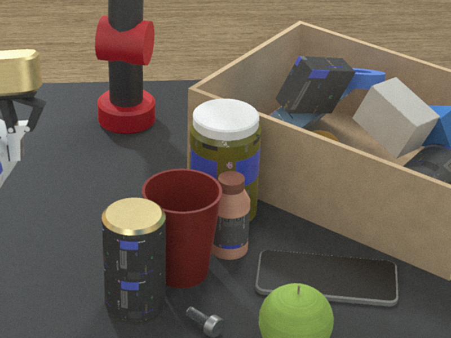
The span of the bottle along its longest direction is 0.106 m.
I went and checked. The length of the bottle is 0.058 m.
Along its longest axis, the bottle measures 0.058 m.
